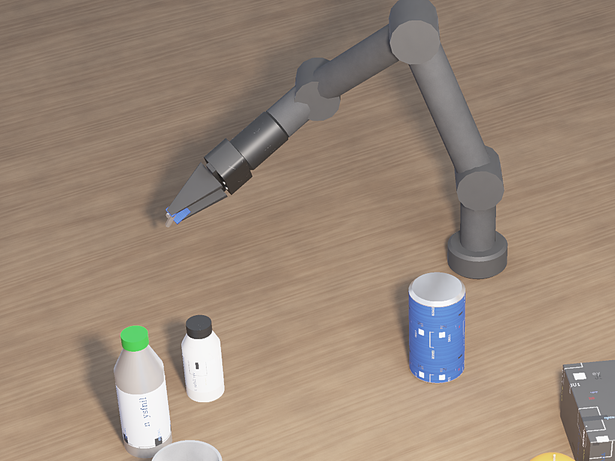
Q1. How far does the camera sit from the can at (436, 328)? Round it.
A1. The camera is 1.9 metres from the can at (436, 328).

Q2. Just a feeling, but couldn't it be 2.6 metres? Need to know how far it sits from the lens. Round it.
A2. That's 1.9 metres.

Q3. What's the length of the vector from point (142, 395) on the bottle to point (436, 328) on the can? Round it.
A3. I'd say 0.4 metres.

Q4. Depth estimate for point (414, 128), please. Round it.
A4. About 2.4 metres.

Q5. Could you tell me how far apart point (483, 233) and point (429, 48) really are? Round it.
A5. Around 0.3 metres, point to point.

